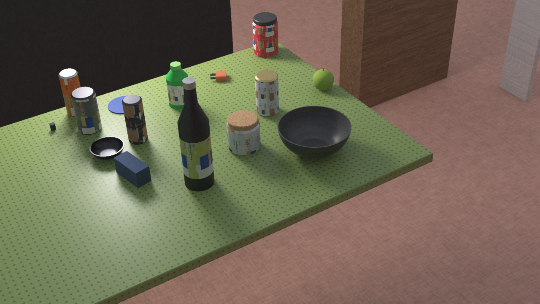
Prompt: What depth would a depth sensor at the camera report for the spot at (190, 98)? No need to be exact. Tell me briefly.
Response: About 1.7 metres from the camera.

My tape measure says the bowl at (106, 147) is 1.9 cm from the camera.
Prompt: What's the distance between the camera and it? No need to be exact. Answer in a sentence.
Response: 1.9 cm can't be right. It looks like about 1.9 metres.

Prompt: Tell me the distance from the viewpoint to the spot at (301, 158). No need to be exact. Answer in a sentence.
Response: The camera is 1.9 metres from the spot at (301, 158).

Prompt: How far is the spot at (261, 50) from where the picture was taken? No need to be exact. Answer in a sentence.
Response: It's about 2.3 metres away.

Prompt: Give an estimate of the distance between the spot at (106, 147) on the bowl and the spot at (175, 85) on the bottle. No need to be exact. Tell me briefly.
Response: 0.3 metres

